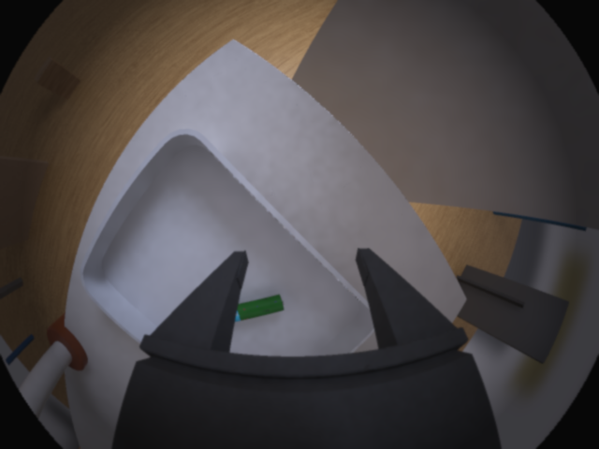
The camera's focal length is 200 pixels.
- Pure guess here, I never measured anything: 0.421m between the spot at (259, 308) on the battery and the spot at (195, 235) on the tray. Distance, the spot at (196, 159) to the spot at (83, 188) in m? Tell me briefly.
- About 1.408m.
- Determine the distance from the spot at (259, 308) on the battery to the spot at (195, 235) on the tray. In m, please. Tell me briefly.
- Straight line: 0.095m.
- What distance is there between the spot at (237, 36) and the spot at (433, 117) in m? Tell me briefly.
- Around 1.321m.
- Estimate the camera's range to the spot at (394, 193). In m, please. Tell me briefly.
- Close to 0.236m.
